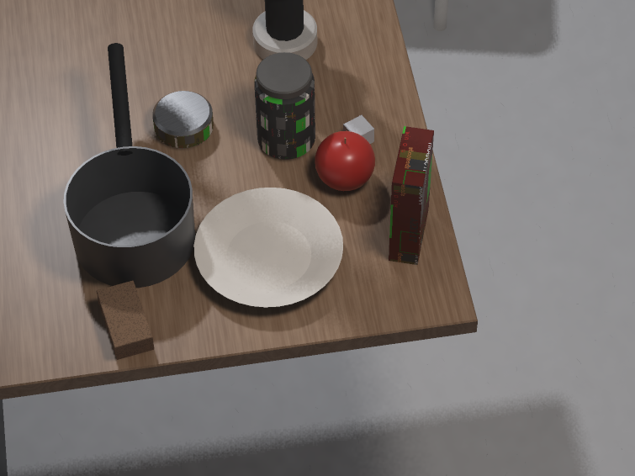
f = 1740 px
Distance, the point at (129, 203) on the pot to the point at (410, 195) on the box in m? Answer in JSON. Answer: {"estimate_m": 0.42}
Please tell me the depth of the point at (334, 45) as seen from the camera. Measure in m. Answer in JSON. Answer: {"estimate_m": 2.59}
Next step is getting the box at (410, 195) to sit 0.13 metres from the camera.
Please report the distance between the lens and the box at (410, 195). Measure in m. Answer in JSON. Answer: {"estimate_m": 2.23}
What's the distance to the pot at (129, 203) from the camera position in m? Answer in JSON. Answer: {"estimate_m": 2.41}
